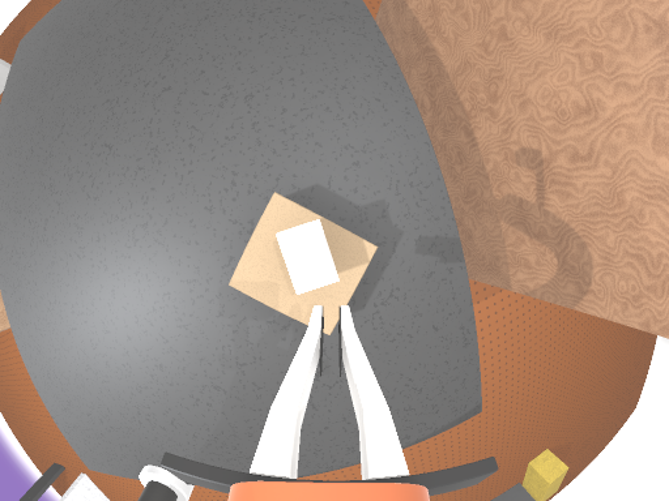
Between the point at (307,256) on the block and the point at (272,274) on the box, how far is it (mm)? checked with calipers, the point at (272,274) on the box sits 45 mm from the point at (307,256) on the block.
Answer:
45 mm
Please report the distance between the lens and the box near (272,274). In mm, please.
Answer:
about 204 mm
